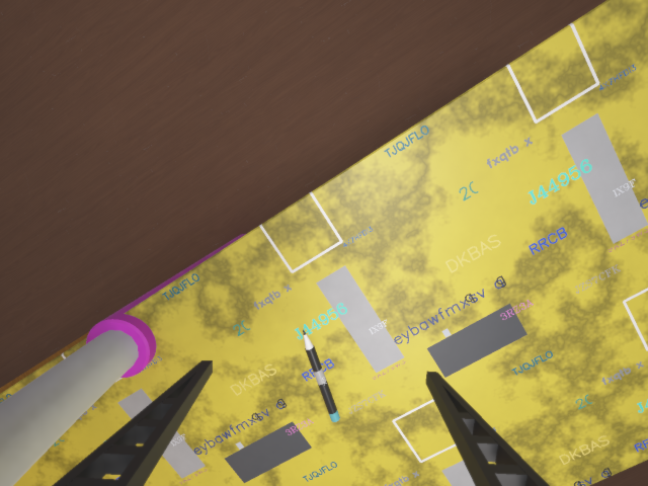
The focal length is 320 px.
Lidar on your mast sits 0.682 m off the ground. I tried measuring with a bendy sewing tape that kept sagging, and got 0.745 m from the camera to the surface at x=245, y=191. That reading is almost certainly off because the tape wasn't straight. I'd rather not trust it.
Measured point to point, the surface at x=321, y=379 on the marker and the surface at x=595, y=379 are 0.391 m apart.
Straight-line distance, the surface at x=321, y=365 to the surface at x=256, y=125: 0.826 m.
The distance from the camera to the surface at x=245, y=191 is 1.078 m.
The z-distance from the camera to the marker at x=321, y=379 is 0.453 m.
